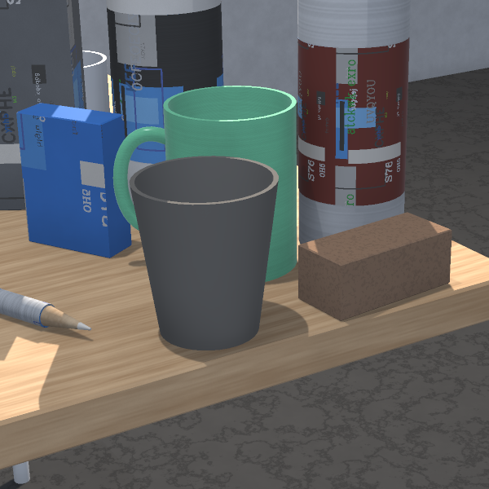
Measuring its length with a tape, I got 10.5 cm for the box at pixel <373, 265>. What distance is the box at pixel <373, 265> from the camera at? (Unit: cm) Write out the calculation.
Real size: about 10.5 cm (from the question)
Opposite edges: (298, 289), (450, 243)
Size in pixels = sqrt((450 - 298)^2 + (289 - 243)^2) = 159 px
Focal length: about 1190 px
Distance = focal length * real size / size in pixels = 1190 * 10.5 / 159 = 78.6 cm
